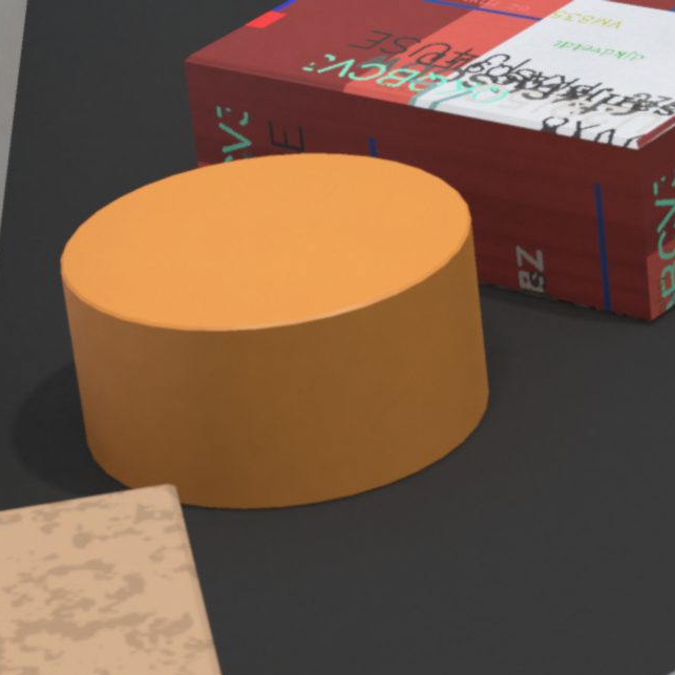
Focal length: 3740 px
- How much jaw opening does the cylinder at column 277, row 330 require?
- The span of the cylinder at column 277, row 330 from edge to edge is 5.2 centimeters.
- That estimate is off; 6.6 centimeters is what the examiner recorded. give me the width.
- The width across the cylinder at column 277, row 330 works out to 6.6 centimeters.
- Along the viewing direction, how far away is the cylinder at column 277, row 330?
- The cylinder at column 277, row 330 is at a depth of 58 centimeters.
